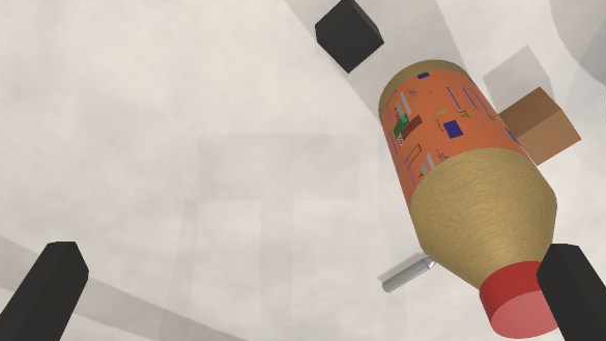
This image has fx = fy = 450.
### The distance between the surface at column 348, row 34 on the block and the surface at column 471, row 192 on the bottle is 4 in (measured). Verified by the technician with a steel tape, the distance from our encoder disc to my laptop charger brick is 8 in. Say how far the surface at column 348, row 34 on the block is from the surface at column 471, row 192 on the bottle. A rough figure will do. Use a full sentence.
Between the surface at column 348, row 34 on the block and the surface at column 471, row 192 on the bottle, the distance is 4 in.

